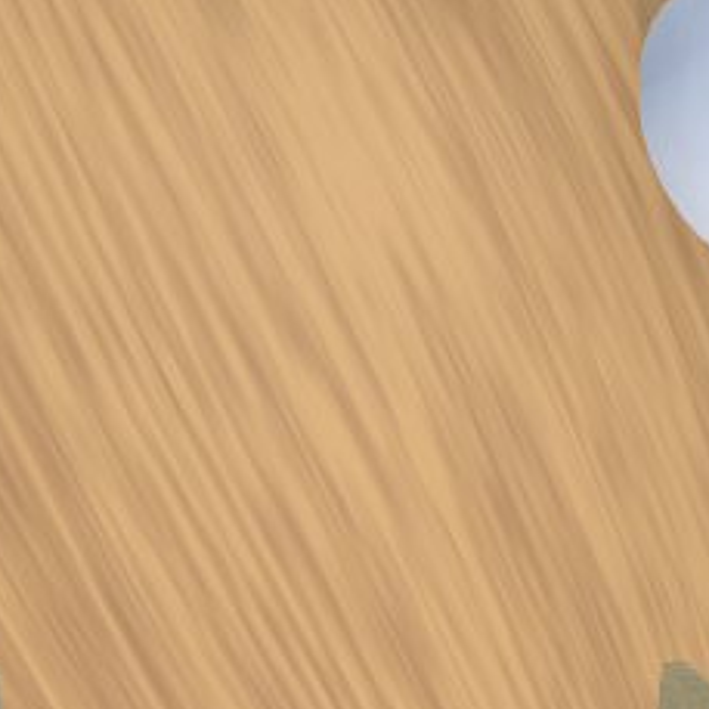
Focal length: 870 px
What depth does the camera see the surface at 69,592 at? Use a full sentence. The z-distance from the camera to the surface at 69,592 is 0.2 meters.
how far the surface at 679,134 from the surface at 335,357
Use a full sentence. In the real scene, the surface at 679,134 and the surface at 335,357 are separated by 0.1 meters, point to point.
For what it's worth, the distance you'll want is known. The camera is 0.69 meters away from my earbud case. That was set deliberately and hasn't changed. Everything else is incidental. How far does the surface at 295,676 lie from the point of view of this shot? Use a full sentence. The scene depth at the surface at 295,676 is 0.21 meters.
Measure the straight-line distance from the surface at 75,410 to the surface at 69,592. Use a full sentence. The distance from the surface at 75,410 to the surface at 69,592 is 0.05 meters.
